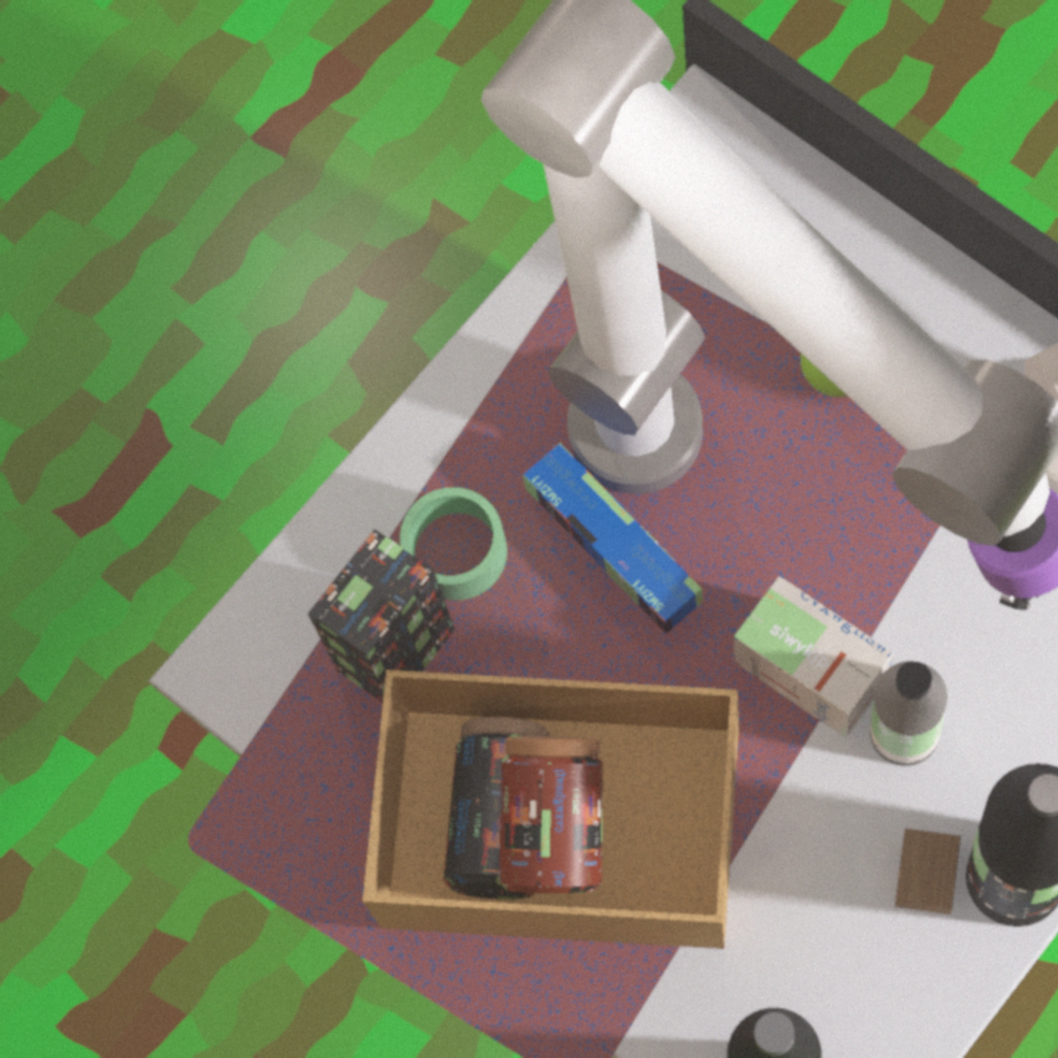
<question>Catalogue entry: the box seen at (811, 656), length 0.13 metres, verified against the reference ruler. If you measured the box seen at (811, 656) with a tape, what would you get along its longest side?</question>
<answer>0.13 metres</answer>
